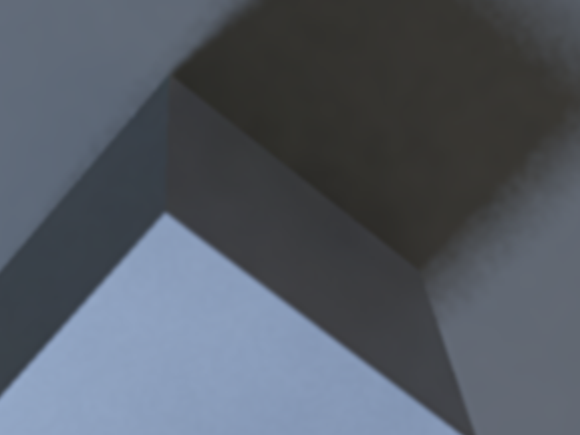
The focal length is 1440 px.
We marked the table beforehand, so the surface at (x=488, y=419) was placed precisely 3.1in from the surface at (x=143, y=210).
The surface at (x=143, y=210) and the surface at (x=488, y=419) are 3.1in apart.
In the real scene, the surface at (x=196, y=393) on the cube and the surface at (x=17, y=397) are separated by 0.8in, point to point.
